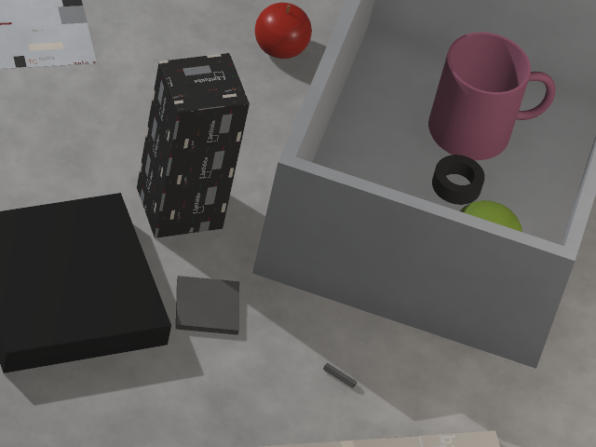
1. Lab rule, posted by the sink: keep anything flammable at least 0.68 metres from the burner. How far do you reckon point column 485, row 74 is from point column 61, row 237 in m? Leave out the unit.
0.51
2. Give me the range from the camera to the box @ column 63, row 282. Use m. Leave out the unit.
2.83
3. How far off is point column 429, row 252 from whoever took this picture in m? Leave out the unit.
2.82
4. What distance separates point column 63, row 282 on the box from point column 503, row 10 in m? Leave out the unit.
0.59
